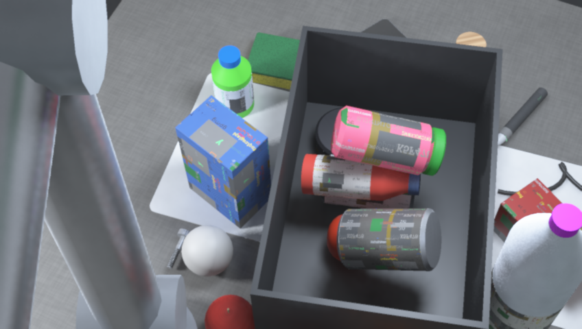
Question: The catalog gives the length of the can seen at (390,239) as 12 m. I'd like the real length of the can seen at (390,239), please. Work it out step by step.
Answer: 12 m can't be right, so I'll go by the picture.
Distance ≈ 105.1 cm
Opposite edges: (337, 239), (440, 239)
Size in pixels = 440 - 337 = 103 px
Focal length ≈ 880 px
True size = distance × size in pixels / focal length = 105.1 × 103 / 880 = 12.3 cm
